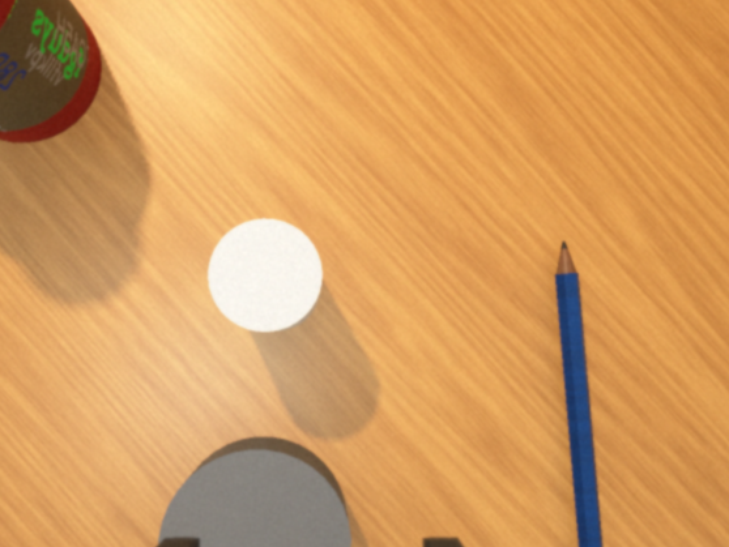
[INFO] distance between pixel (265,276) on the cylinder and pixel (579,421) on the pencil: 11.4 cm
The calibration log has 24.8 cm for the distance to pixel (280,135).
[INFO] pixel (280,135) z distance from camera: 24.8 cm
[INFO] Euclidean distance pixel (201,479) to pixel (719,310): 17.1 cm
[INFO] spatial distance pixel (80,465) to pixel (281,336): 7.2 cm
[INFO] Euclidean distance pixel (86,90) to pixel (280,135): 6 cm
